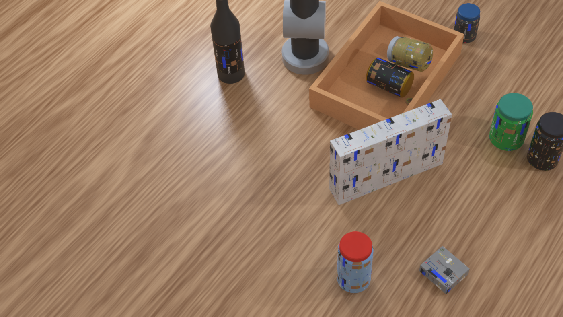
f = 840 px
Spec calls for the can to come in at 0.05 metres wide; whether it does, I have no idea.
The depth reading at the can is 2.2 metres.
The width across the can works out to 0.07 metres.
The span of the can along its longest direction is 0.12 metres.
